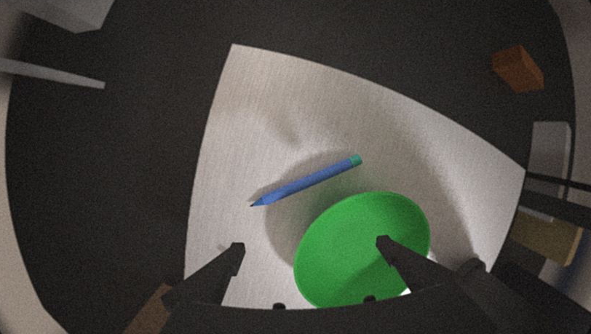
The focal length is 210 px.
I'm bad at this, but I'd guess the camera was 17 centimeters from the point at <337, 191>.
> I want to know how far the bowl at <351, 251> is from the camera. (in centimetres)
~23 centimeters
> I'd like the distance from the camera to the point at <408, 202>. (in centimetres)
~18.2 centimeters
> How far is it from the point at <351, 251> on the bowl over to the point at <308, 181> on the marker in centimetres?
~10.3 centimeters
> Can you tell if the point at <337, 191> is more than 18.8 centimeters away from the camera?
yes
